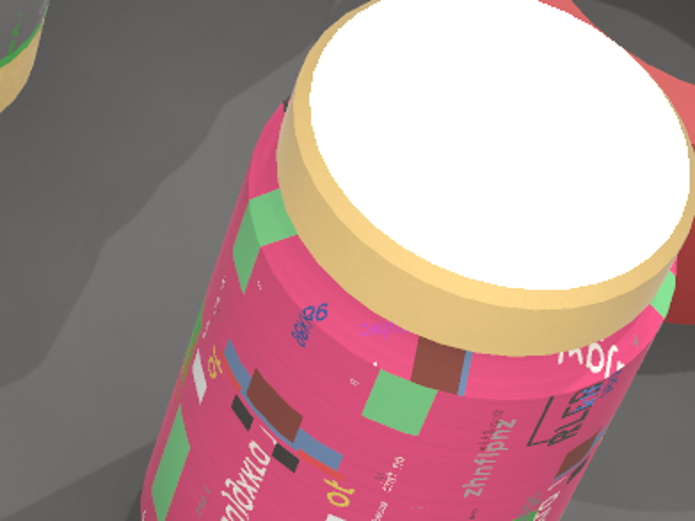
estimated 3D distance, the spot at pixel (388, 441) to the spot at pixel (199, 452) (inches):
1.7
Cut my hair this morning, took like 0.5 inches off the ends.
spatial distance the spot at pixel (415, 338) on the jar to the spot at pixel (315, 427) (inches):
1
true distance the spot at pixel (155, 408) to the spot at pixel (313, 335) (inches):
4
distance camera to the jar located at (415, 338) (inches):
17.6
